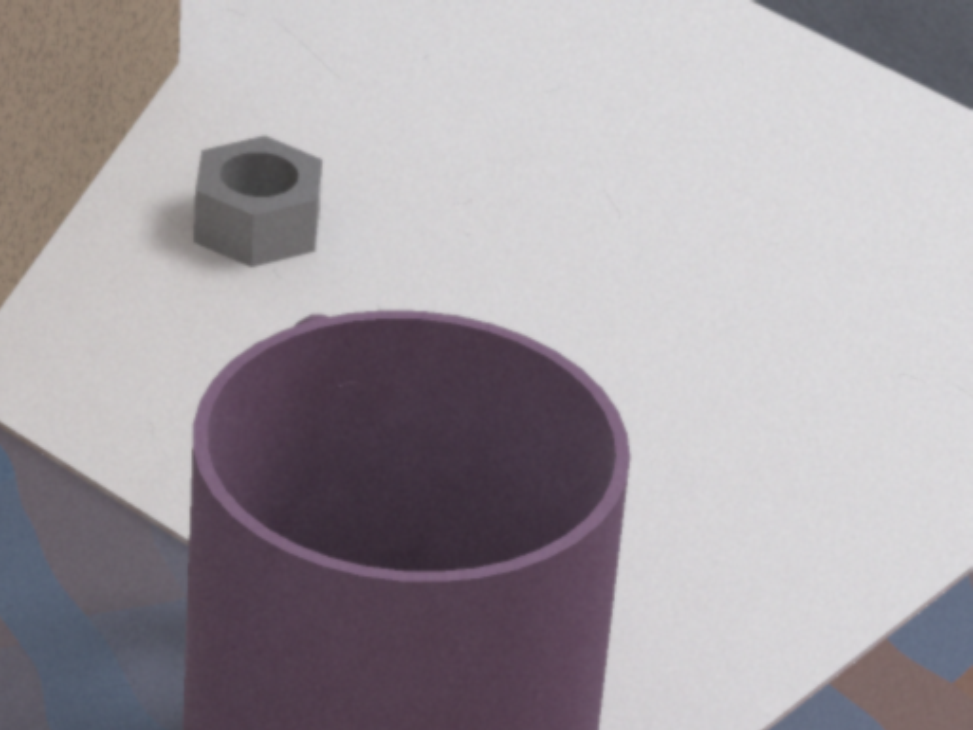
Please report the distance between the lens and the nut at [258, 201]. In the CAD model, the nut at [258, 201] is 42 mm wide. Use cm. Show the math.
Actual size ~ 4.2 cm (from the question)
Opposite edges: (197, 197), (320, 204)
Size in the image = sqrt((320 - 197)**2 + (204 - 197)**2) = 123 px
Focal length ~ 4200 px
Depth = focal length * actual size / size in the image = 4200 * 4.2 / 123 = 143.4 cm
